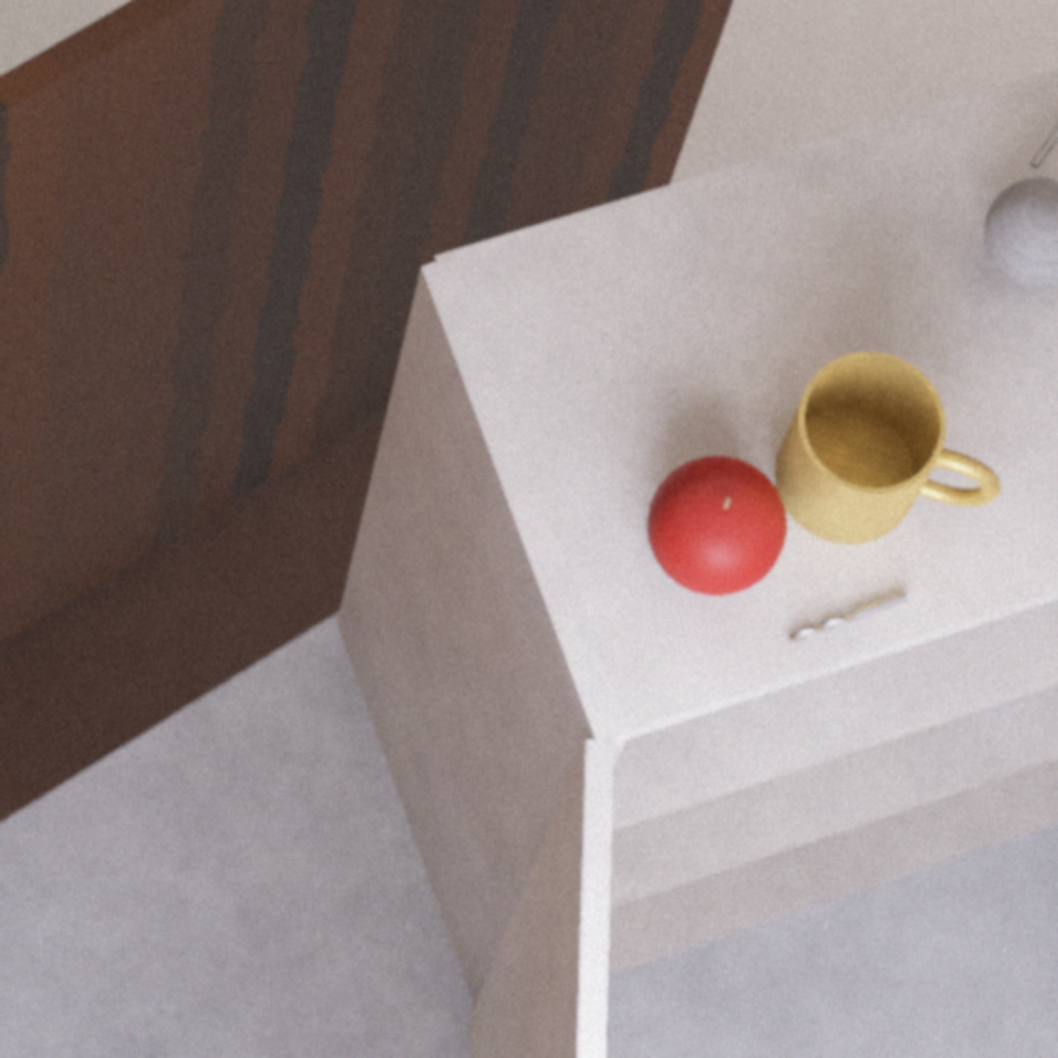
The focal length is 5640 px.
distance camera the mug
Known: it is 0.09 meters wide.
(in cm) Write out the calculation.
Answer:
Real size = 9.0 cm (given)
Edges: (774, 474), (944, 421)
Apparent size = √((944 - 774)² + (474 - 421)²) = 178 px
Distance = focal length · real size / apparent size = 5640 · 9.0 / 178 = 285.2 cm
